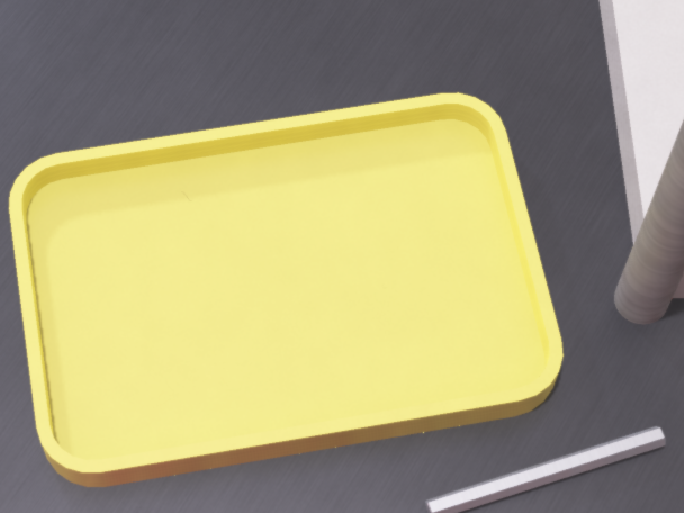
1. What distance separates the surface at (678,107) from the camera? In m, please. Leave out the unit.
0.49
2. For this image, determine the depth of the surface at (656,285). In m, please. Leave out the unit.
0.456
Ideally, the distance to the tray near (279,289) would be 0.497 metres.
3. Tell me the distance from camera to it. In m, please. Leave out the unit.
0.477
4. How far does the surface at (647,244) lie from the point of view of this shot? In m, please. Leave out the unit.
0.442
